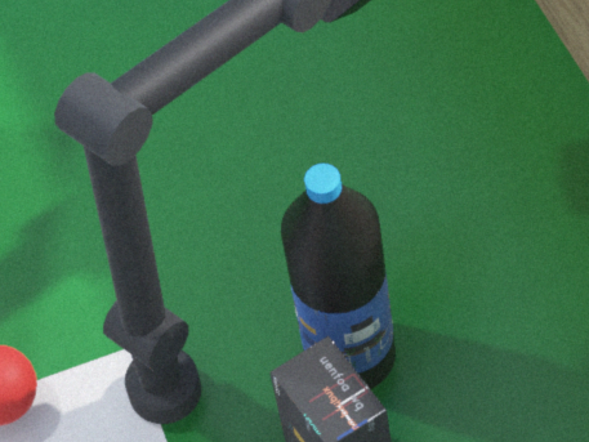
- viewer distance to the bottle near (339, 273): 6.5 feet
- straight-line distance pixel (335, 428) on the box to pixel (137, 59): 2 feet
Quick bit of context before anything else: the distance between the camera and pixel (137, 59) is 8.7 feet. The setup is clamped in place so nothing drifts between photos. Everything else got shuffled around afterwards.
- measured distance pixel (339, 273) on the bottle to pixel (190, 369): 0.9 feet
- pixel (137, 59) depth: 8.7 feet
